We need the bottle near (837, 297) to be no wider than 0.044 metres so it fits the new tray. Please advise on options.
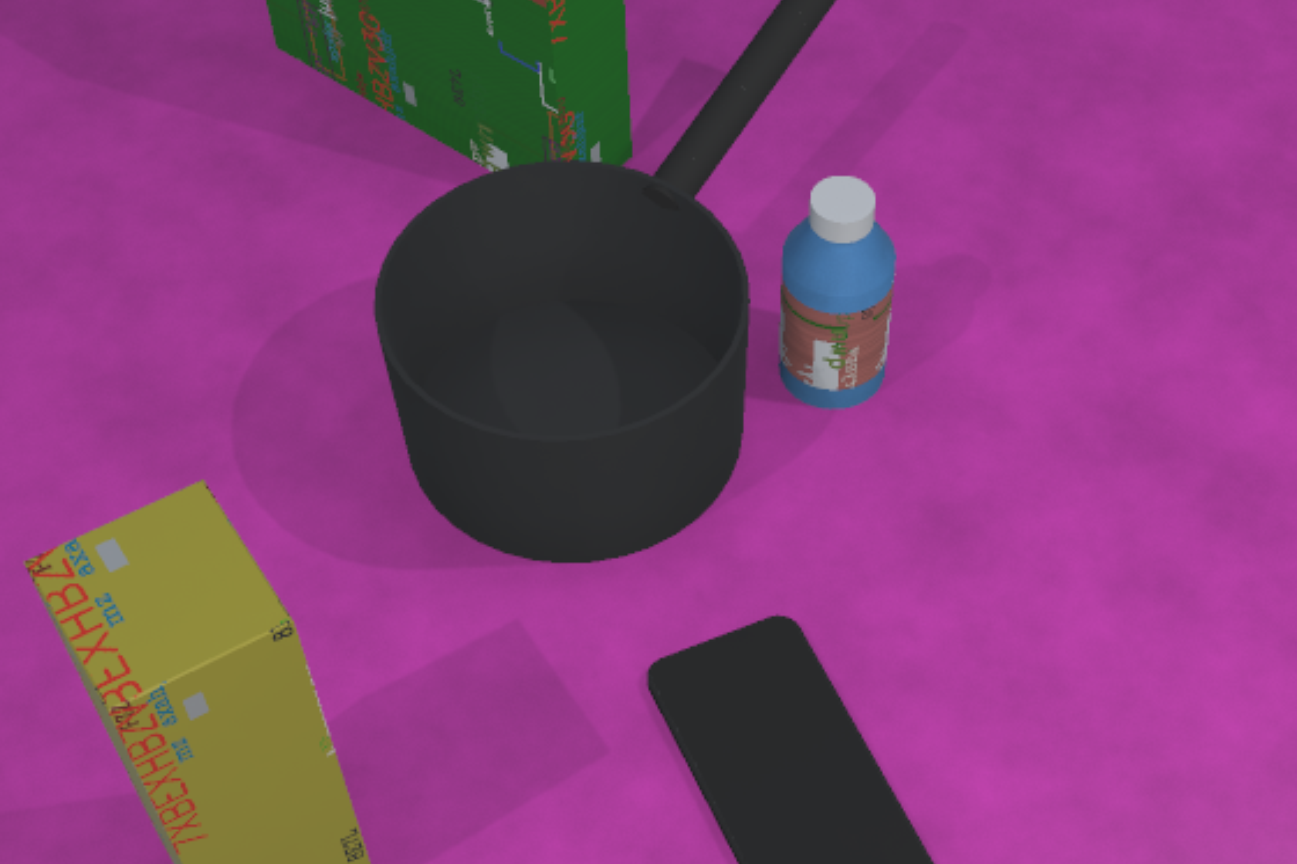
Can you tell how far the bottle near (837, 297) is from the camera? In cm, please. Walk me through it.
Physical size ≈ 5.1 cm
Edges: (782, 287), (890, 297)
Apparent size = √((890 - 782)² + (297 - 287)²) = 108 px
Focal length ≈ 2090 px
Distance = focal length × physical size / apparent size = 2090 × 5.1 / 108 = 98.7 cm
